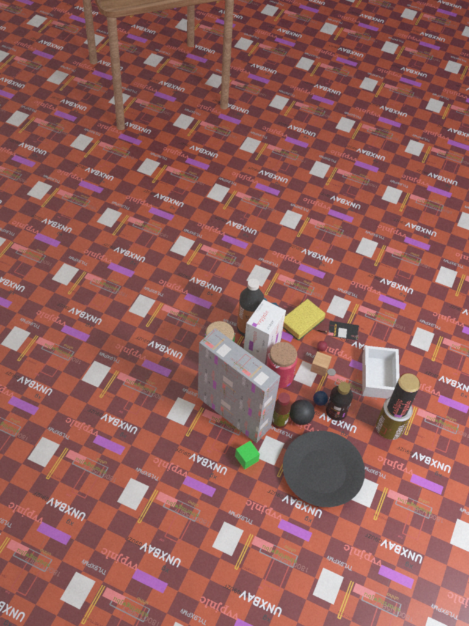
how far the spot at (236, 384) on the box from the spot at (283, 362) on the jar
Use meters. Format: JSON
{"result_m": 0.19}
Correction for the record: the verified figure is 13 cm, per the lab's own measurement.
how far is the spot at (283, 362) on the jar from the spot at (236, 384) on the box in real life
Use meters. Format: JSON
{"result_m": 0.13}
